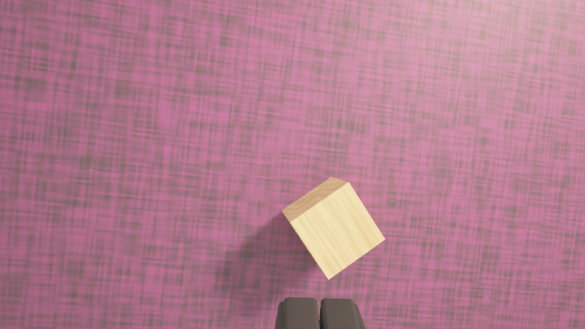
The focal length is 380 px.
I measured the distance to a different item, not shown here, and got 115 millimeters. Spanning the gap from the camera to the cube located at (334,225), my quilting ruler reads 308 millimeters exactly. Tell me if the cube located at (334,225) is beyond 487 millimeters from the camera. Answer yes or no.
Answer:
No
